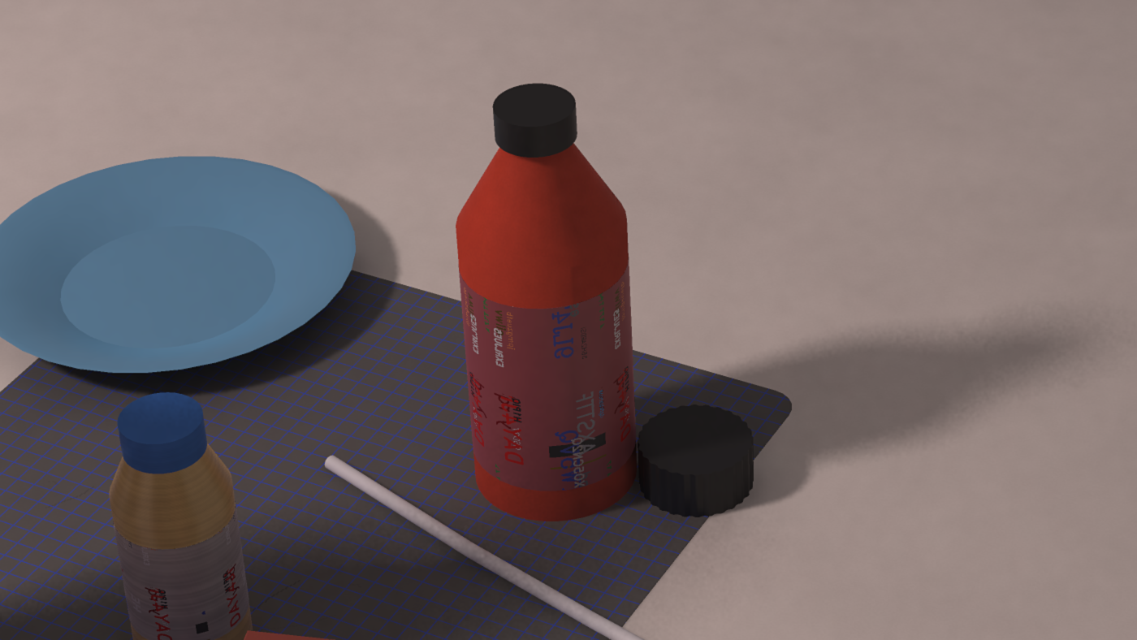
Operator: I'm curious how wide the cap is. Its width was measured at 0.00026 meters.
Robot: It looks closer to 0.044 meters, so I'd double-check that 0.00026 meters.
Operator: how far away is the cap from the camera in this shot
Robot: roughly 1.175 meters
